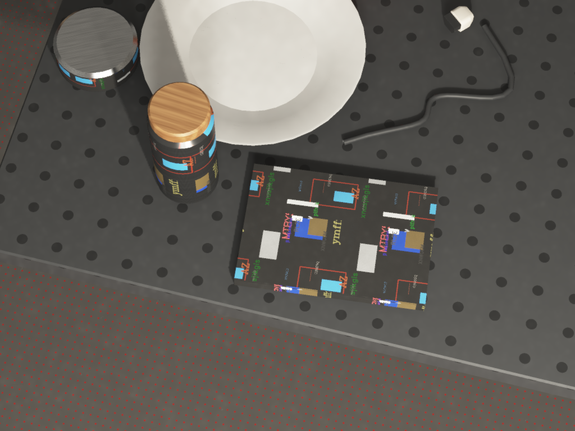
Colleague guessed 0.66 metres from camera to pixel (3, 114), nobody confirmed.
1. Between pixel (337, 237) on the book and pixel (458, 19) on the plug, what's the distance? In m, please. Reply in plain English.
~0.27 metres
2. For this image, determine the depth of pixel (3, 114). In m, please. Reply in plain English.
That's 2.2 metres.
